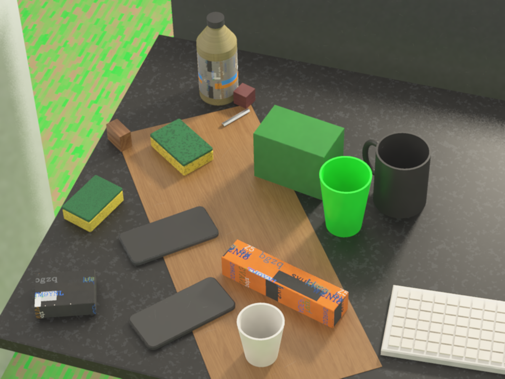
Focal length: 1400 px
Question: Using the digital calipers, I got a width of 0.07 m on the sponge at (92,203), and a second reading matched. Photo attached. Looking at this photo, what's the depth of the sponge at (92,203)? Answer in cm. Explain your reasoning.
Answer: Actual size ~ 7.0 cm, as given
Endpoints: (79, 189), (106, 216)
Apparent size = sqrt((106 - 79)**2 + (216 - 189)**2) = 38 px
Depth = focal length * actual size / apparent size = 1400 * 7.0 / 38 = 257.9 cm
